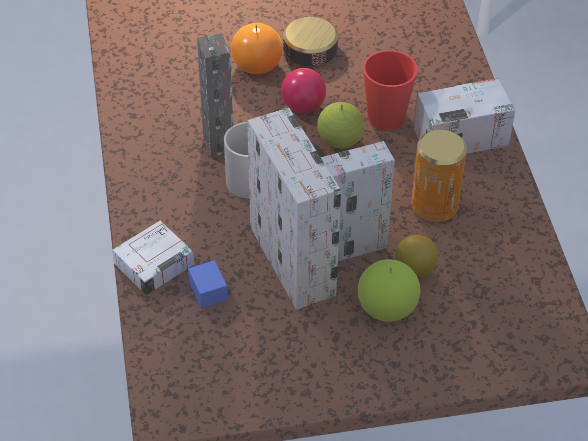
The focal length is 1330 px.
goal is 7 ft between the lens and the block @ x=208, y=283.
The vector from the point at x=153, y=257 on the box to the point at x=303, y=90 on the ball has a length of 1.2 ft.
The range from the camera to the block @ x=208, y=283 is 5.7 ft.
